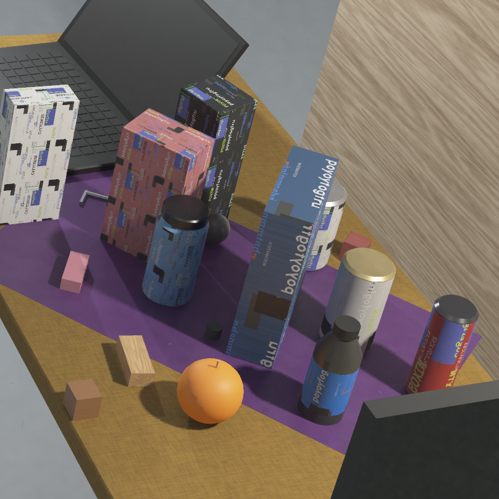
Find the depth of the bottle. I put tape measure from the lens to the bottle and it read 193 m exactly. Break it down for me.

193 m can't be right, so I'll go by the picture.
Actual span ≈ 5.4 cm
Endpoints: (310, 362), (356, 377)
Apparent span = sqrt((356 - 310)^2 + (377 - 362)^2) = 48 px
Focal length ≈ 1700 px
Depth = focal length * actual span / apparent span = 1700 * 5.4 / 48 = 191.2 cm
